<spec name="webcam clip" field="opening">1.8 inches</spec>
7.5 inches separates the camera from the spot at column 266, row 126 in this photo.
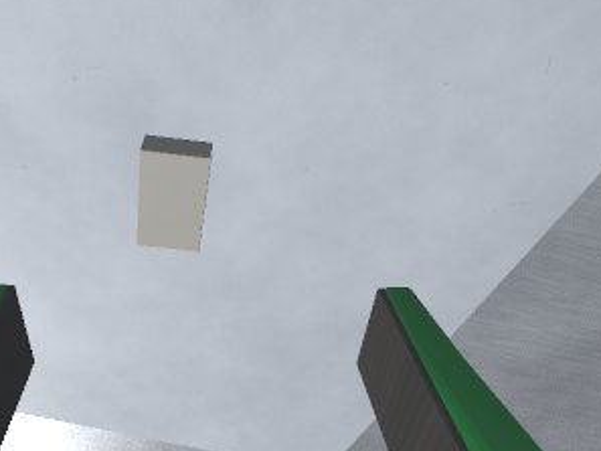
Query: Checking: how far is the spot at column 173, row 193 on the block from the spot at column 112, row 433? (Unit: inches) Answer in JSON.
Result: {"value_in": 8.2}
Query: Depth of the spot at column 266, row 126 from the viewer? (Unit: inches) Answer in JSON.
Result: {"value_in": 7.5}
